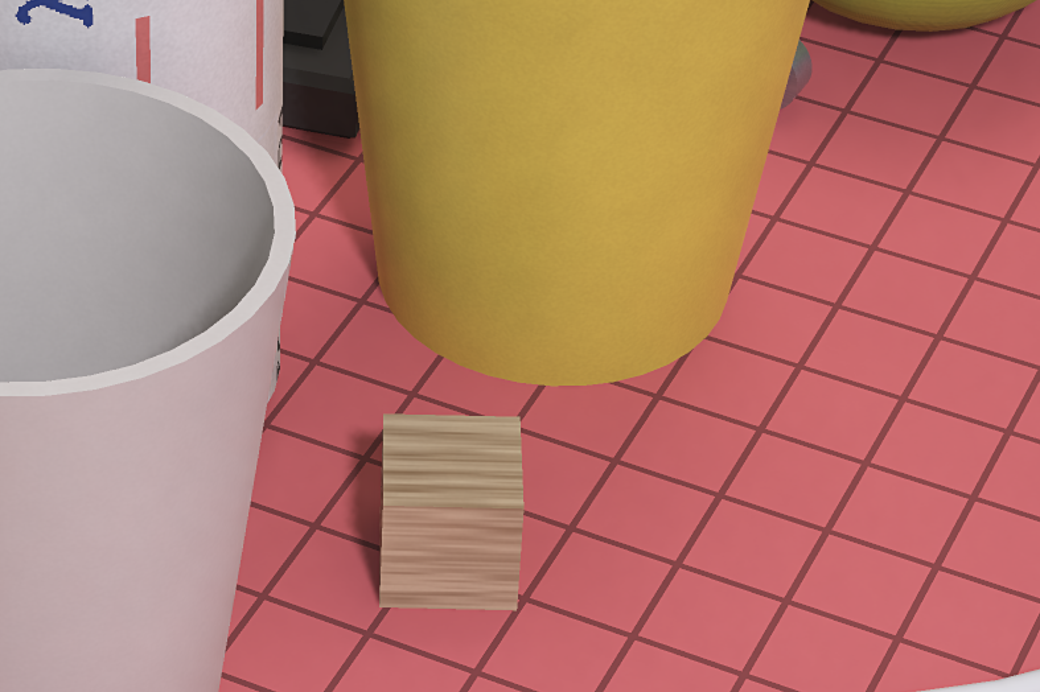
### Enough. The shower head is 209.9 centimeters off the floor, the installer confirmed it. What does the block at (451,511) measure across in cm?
2.2 centimeters

